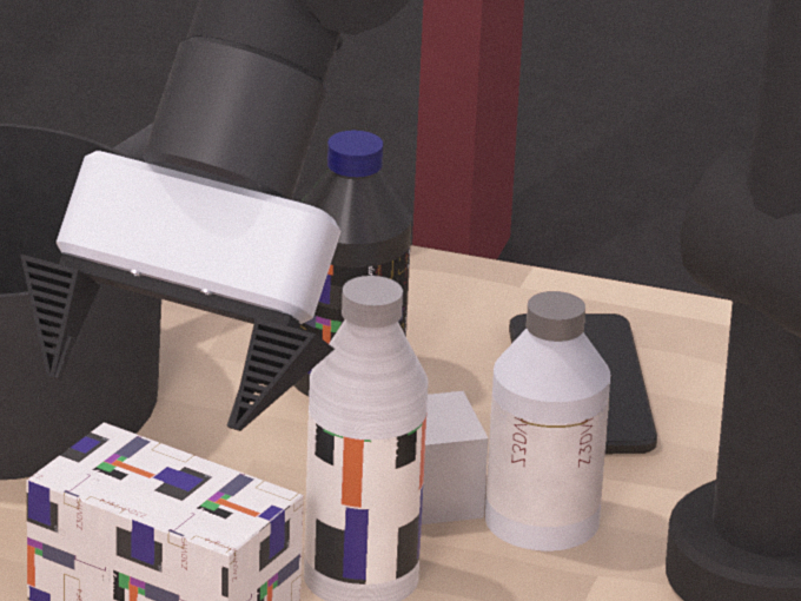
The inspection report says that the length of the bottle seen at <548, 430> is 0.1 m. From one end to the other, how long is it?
0.1 m
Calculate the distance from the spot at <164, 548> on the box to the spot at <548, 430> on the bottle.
0.16 m
